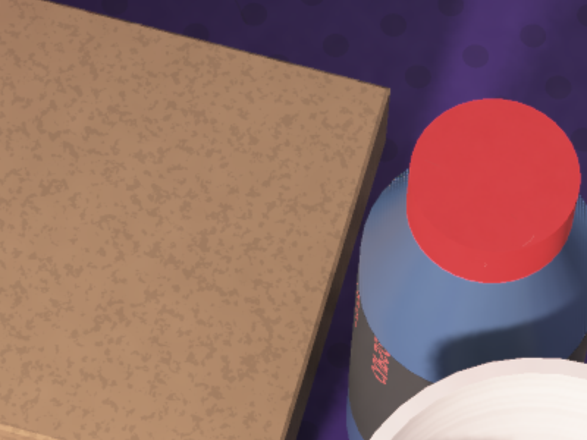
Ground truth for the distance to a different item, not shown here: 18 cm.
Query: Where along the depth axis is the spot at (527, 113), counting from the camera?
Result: approximately 68.8 cm
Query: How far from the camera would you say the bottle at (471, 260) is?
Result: approximately 68.1 cm
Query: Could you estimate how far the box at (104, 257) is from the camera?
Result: approximately 76.9 cm
